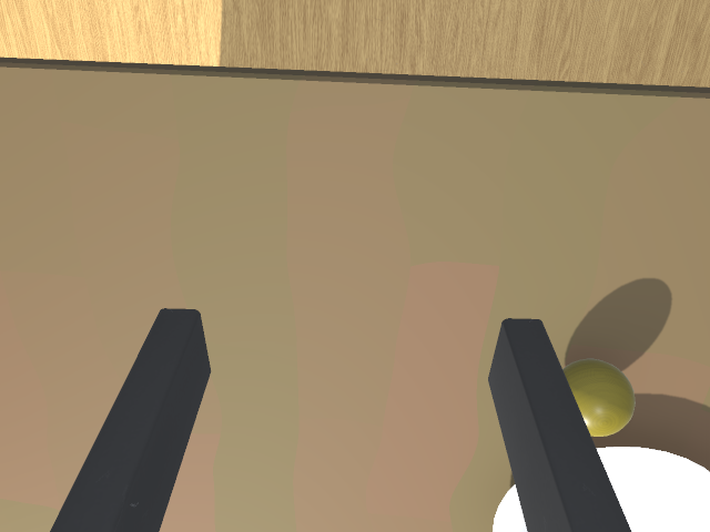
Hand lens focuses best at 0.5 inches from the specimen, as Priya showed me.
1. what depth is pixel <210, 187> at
10.7 inches
